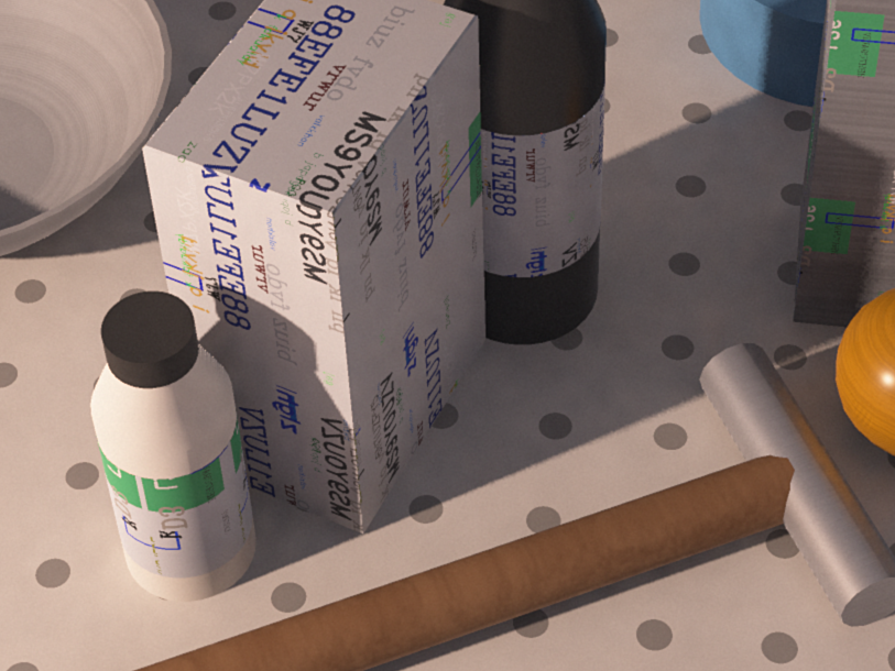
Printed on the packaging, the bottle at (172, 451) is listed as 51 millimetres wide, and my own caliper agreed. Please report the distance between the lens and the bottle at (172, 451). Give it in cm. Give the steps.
Real size ~ 5.1 cm (as stated)
Edges: (102, 457), (239, 434)
Size in pixels = sqrt((239 - 102)**2 + (457 - 434)**2) = 139 px
Focal length ~ 2220 px
Depth = focal length * real size / size in pixels = 2220 * 5.1 / 139 = 81.5 cm
